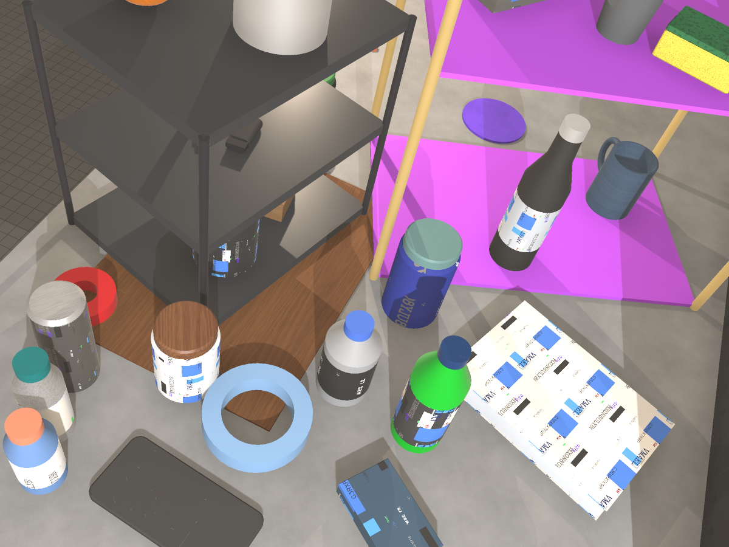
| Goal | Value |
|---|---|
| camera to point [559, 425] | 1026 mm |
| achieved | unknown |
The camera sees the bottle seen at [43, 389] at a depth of 670 mm.
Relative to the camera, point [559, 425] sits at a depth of 824 mm.
